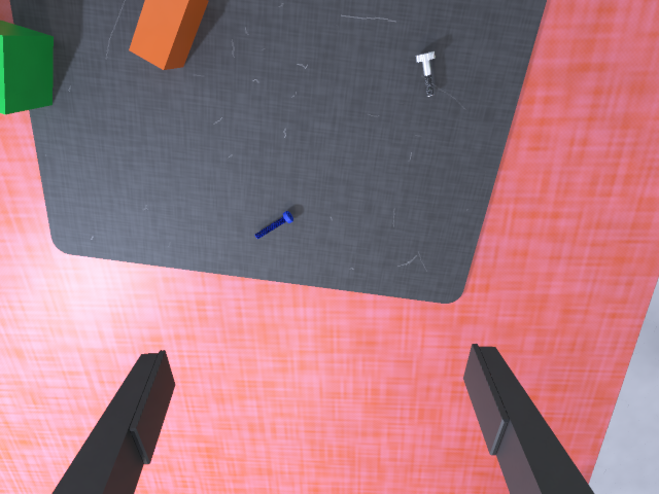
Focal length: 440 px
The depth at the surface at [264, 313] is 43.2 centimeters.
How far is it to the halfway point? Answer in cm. 21.6
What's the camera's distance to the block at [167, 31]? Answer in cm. 29.2
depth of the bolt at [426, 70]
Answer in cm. 31.8
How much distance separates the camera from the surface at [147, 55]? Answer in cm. 29.9
